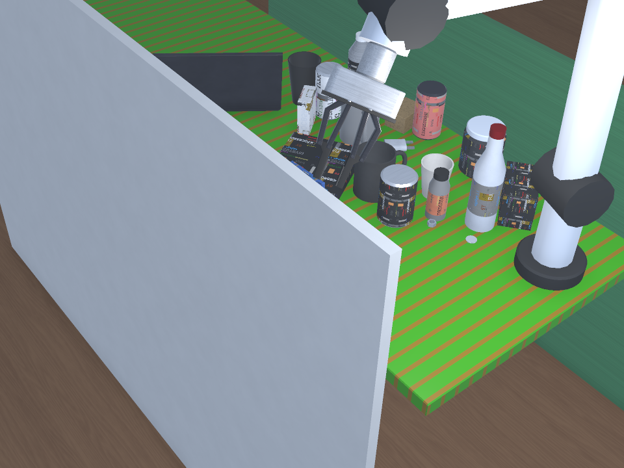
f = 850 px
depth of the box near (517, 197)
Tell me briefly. The camera is 1.67 m from the box near (517, 197).
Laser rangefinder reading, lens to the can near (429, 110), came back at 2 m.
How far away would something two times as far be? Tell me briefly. That would be 4 m.
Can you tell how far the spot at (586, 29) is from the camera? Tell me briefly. 1.36 m from the camera.
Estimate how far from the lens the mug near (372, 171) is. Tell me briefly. That's 1.82 m.
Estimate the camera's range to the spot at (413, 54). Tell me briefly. That's 2.57 m.
